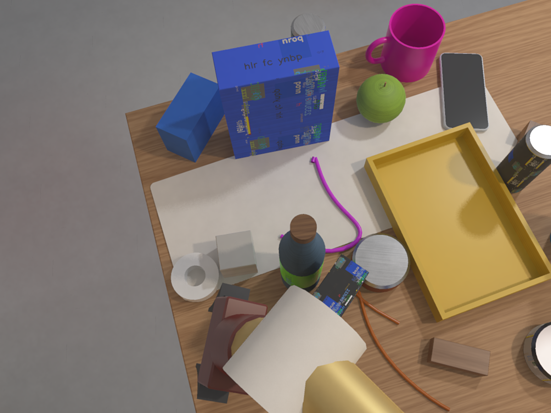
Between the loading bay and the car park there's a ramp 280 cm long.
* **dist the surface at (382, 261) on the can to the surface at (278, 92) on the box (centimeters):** 28.6
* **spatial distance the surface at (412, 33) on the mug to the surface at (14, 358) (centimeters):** 147.6
